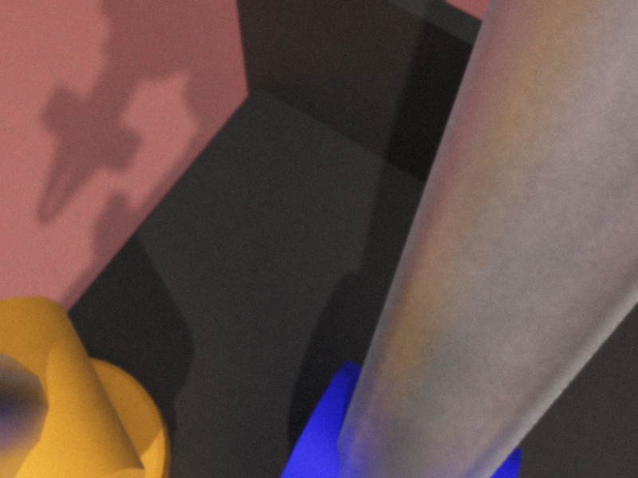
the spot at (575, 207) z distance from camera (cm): 21.2
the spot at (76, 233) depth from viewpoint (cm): 169.7
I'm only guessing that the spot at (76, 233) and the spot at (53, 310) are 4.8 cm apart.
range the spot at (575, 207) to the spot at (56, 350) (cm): 34.6
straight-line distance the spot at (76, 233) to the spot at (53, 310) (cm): 124.7
